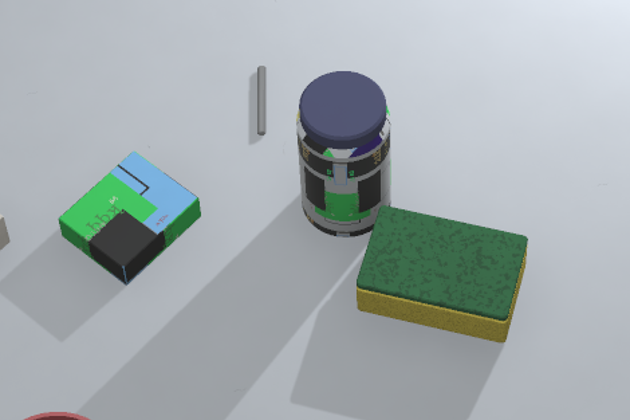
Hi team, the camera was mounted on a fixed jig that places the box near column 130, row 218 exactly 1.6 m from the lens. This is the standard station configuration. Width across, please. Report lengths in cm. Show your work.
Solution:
Distance from the camera ~ 160.0 cm (from the question)
Opposite edges: (88, 255), (170, 178)
Apparent size = sqrt((170 - 88)**2 + (255 - 178)**2) = 112 px
Focal length ~ 2070 px
Physical size = distance from the camera * apparent size / focal length = 160.0 * 112 / 2070 = 8.7 cm
